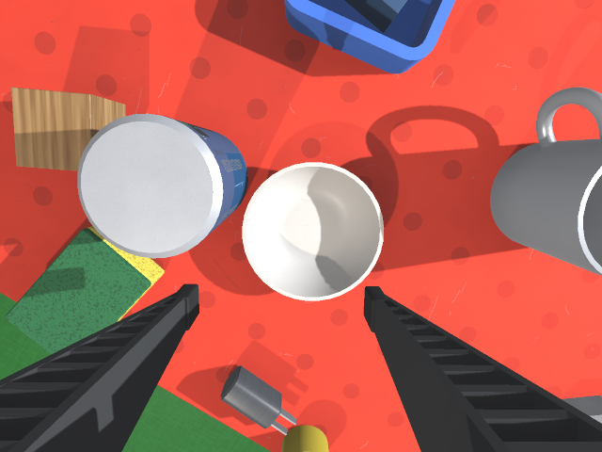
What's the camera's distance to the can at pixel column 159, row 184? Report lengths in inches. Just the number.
7.1

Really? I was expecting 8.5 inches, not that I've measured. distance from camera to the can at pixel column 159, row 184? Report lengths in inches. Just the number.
7.1

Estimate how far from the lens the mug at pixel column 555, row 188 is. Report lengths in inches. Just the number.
8.8

